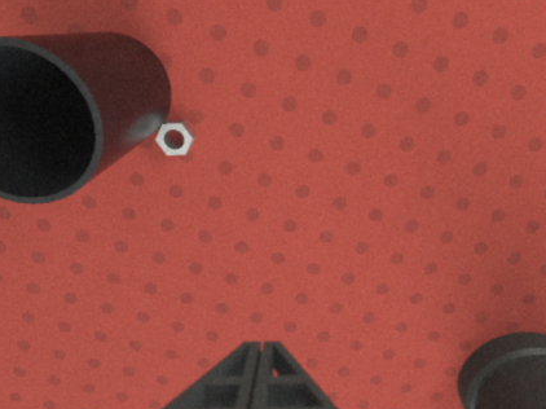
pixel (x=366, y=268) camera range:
30.2 centimetres.
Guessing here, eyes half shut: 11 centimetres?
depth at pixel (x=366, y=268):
30.2 centimetres.
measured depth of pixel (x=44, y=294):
32.6 centimetres.
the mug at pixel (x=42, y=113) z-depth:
24.3 centimetres.
